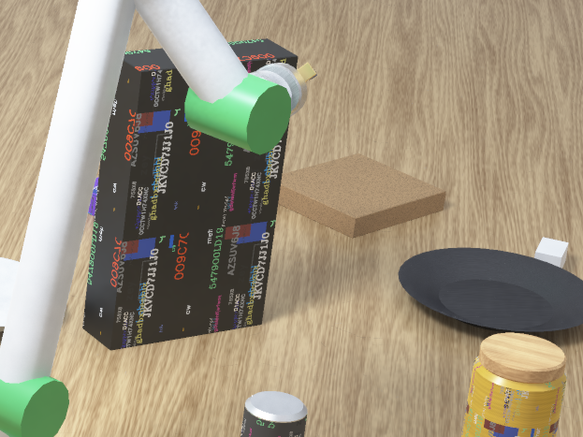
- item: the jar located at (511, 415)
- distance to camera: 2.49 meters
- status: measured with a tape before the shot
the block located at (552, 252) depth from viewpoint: 3.13 meters
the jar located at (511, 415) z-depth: 2.49 meters
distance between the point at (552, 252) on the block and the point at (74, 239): 0.94 meters
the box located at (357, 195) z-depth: 3.22 meters
